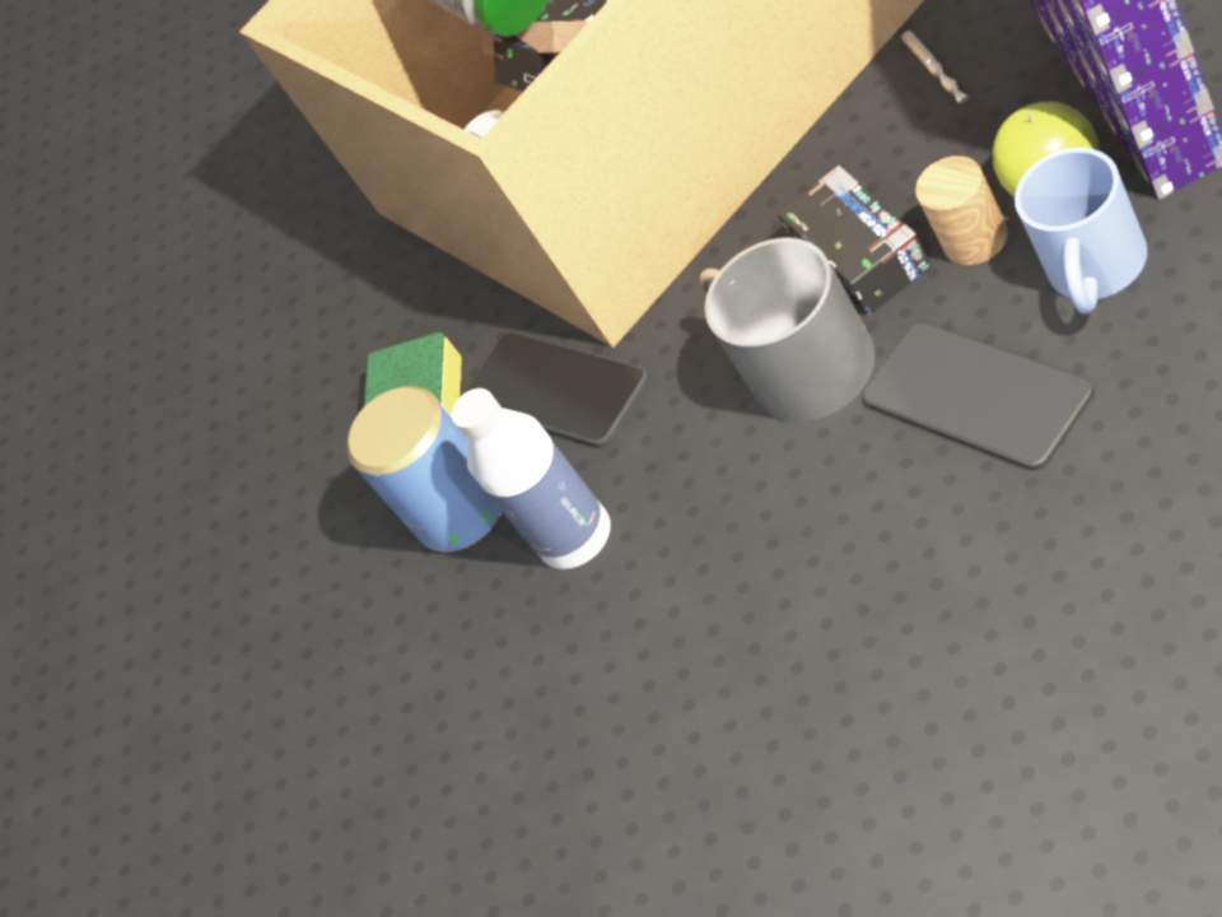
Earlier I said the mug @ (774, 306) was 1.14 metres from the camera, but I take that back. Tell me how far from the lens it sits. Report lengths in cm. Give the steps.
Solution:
Physical size ≈ 12.6 cm
Edge pixels: (745, 251), (835, 411)
Size in pixels = √((835 − 745)² + (411 − 251)²) = 184 px
Focal length ≈ 2410 px
Depth = focal length × physical size / size in pixels = 2410 × 12.6 / 184 = 165.0 cm
